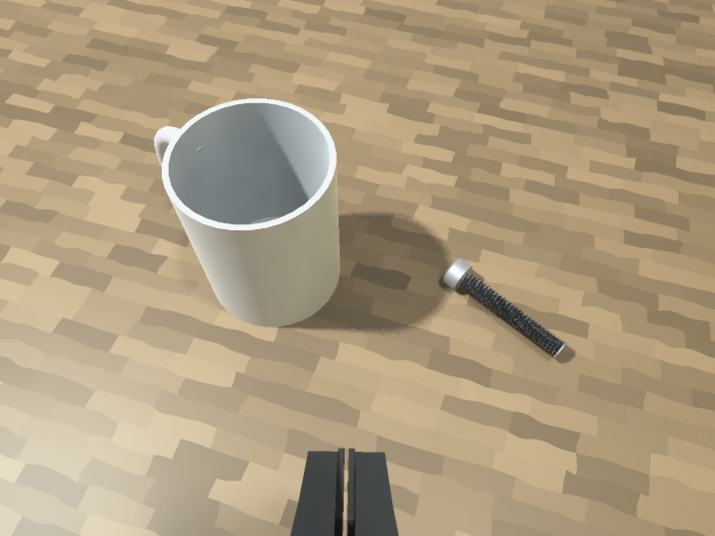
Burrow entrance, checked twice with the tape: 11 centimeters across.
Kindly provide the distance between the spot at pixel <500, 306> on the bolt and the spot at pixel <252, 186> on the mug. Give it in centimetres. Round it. 17
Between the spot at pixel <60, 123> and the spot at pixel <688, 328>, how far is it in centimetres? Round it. 46
